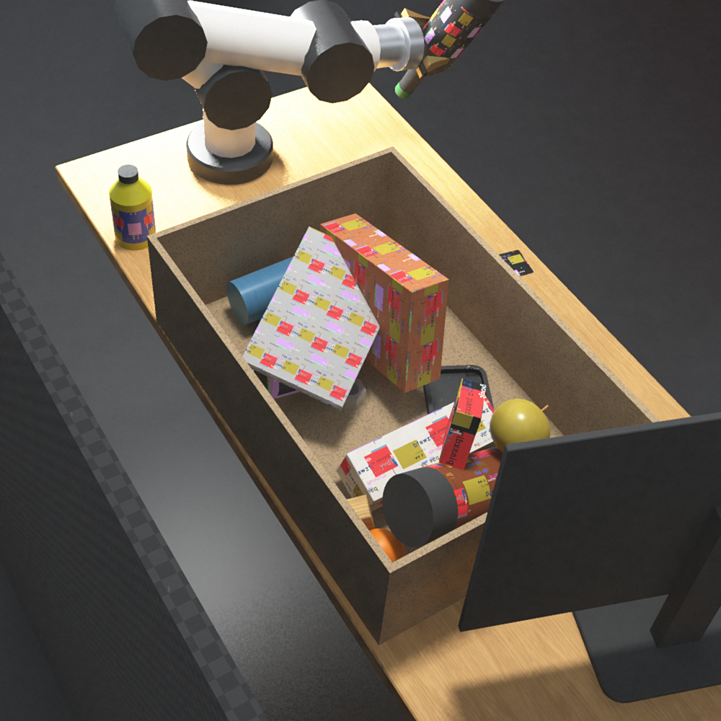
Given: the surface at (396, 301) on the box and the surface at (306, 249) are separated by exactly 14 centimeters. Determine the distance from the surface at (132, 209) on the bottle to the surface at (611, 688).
approximately 84 centimeters
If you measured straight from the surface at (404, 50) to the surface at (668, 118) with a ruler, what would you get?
approximately 172 centimeters
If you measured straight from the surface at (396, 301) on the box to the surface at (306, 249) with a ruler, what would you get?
14 centimeters
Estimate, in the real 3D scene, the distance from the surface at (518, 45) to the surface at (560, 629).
approximately 242 centimeters
